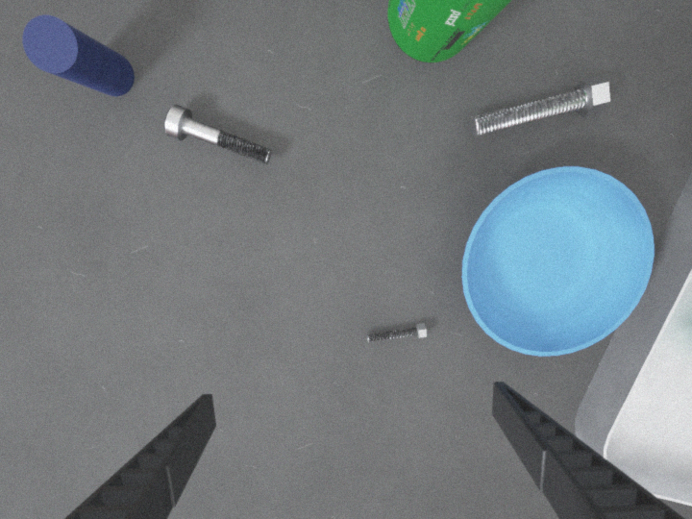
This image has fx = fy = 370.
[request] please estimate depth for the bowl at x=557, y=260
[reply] 25.3 cm
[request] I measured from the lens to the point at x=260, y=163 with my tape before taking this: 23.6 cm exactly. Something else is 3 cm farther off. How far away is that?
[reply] 26.6 cm
